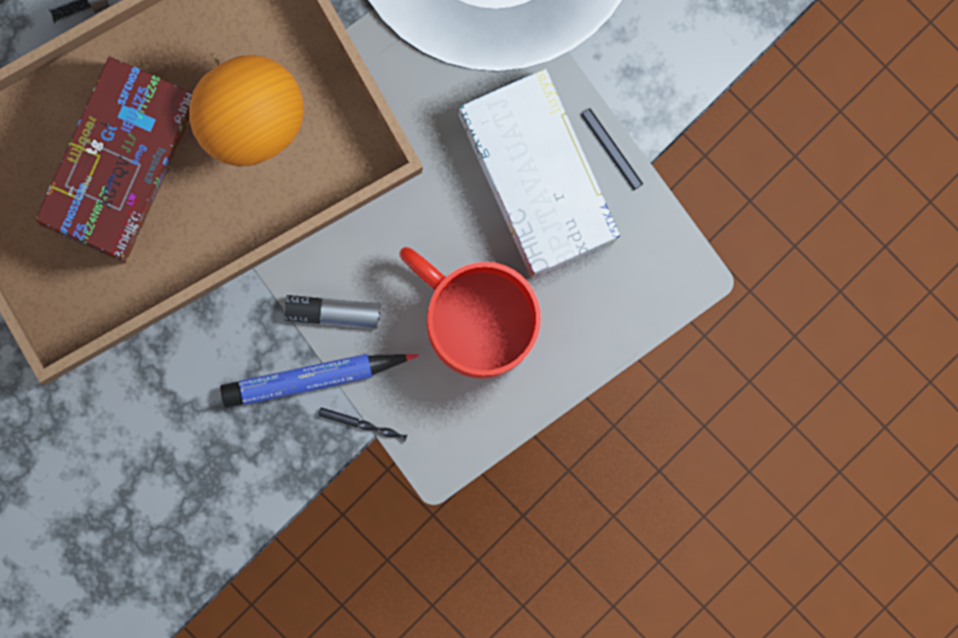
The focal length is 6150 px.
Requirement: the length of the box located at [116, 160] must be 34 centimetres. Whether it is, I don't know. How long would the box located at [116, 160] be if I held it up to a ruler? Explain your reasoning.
Distance ≈ 419.3 cm
Opposite edges: (80, 242), (154, 76)
Apparent span = √((154 - 80)² + (242 - 76)²) = 182 px
Physical span = distance × apparent span / focal length = 419.3 × 182 / 6150 = 12.4 cm
